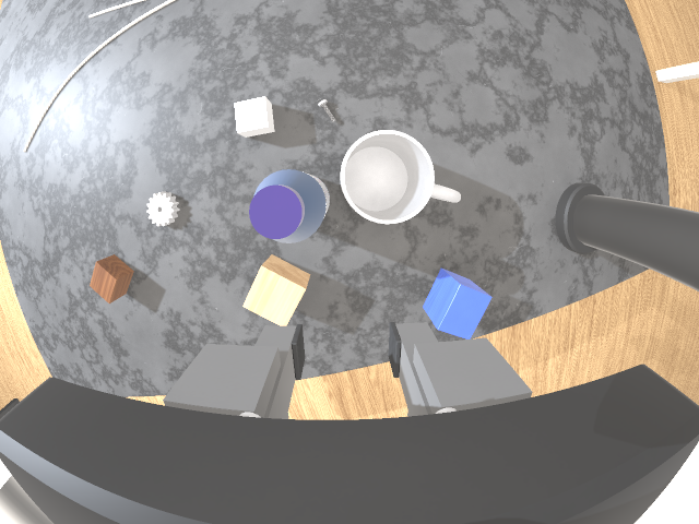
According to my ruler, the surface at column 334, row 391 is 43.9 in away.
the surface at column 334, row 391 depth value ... 43.9 in.
